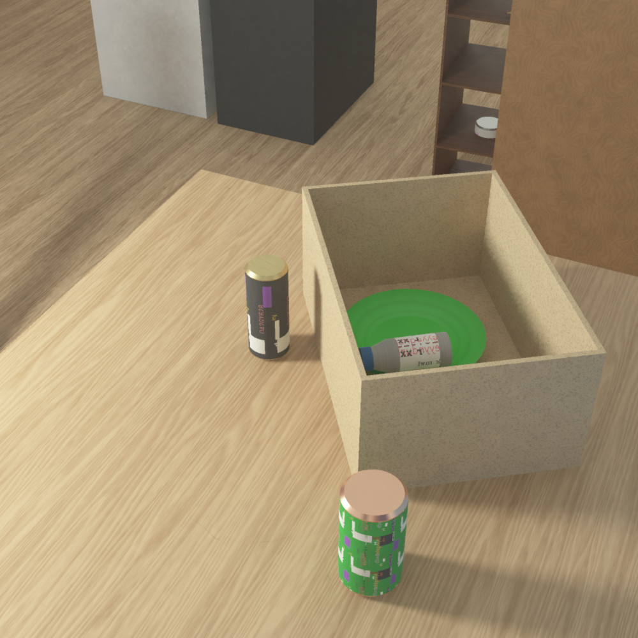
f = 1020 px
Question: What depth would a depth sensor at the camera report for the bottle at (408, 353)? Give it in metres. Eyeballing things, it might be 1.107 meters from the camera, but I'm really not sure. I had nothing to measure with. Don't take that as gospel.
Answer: 1.235

